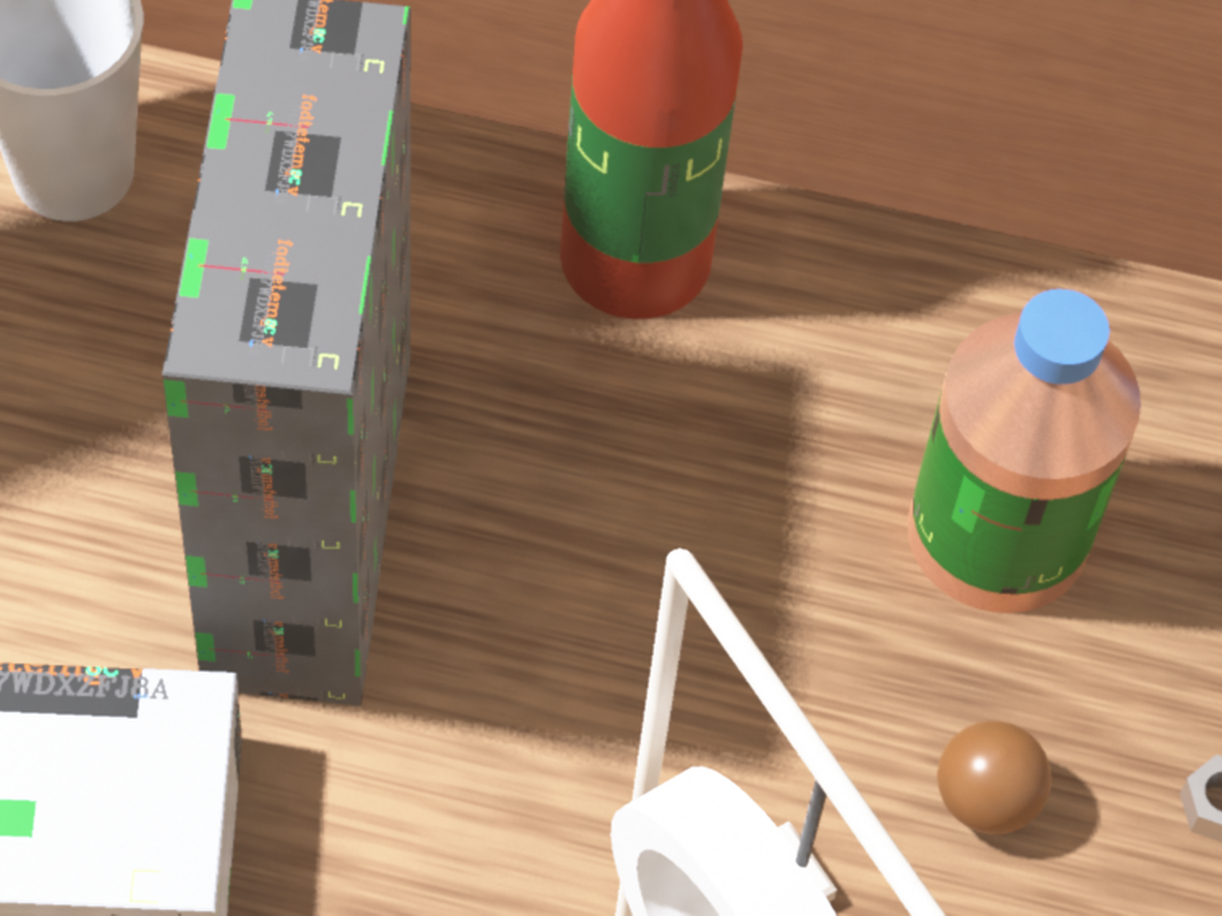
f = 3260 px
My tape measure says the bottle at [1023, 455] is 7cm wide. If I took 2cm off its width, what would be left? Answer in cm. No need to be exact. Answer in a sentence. That comes to 5cm.
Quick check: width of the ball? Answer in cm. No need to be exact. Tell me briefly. 4cm wide.
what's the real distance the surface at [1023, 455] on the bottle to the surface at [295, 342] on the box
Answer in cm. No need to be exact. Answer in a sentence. I get 29cm.
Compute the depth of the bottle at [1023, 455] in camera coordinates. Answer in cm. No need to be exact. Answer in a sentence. That's 117cm.
